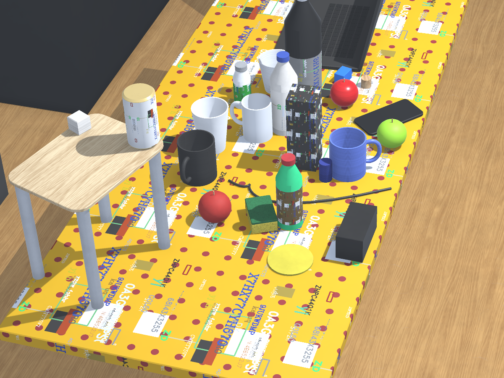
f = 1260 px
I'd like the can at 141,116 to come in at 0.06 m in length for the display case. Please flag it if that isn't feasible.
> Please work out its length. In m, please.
0.13 m
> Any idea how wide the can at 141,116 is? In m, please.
0.07 m
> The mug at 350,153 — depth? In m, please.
2.84 m
